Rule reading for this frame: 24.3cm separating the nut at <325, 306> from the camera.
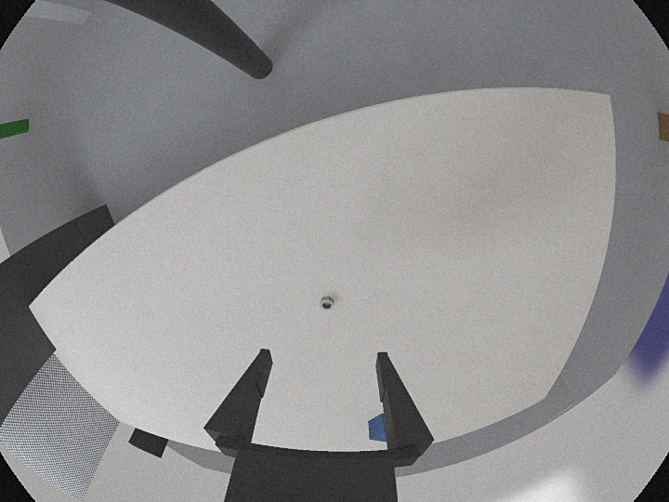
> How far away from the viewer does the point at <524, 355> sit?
About 29.4cm.
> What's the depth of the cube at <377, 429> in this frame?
About 33.1cm.
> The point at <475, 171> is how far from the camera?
About 18.3cm.
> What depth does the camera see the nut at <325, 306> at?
24.3cm.
